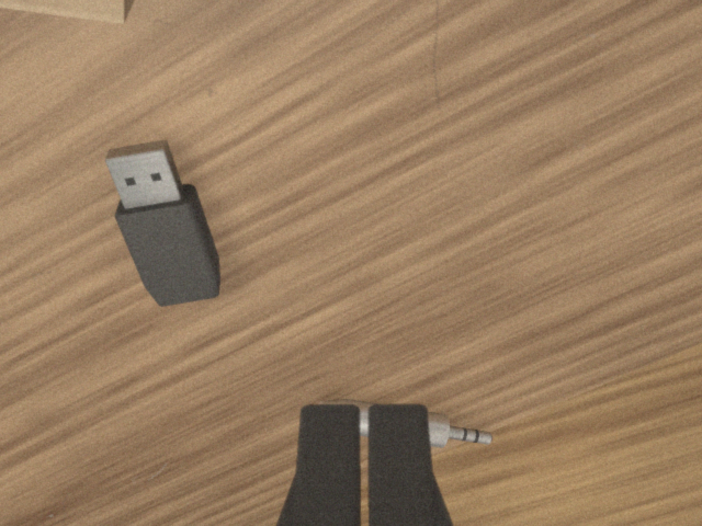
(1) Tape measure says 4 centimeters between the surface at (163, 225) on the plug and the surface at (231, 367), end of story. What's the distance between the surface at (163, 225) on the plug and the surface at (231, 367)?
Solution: 4 centimeters
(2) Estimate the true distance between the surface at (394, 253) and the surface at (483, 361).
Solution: 3 centimeters
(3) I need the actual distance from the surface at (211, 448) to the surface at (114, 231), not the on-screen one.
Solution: 6 centimeters
